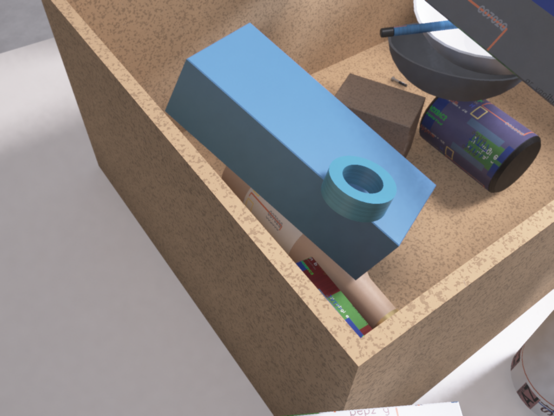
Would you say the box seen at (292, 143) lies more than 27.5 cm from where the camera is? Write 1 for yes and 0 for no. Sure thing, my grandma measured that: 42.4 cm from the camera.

1

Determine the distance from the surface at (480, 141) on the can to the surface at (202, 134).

about 28.9 cm

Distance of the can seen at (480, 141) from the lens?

about 55.8 cm

